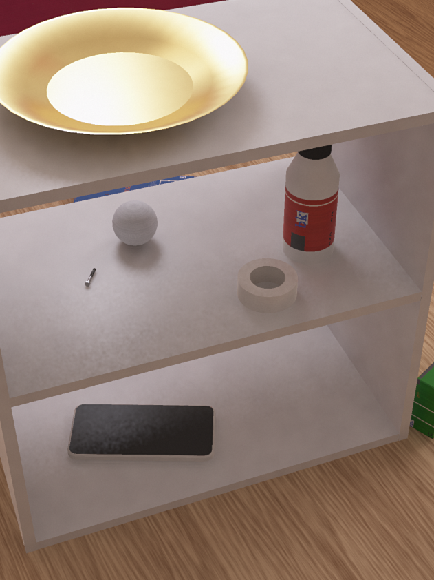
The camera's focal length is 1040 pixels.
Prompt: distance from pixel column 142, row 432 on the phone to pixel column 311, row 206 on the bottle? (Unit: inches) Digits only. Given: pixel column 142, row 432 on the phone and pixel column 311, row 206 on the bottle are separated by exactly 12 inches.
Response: 12

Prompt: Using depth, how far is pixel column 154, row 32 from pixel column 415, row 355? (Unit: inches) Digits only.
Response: 15.5

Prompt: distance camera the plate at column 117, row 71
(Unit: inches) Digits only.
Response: 34.3

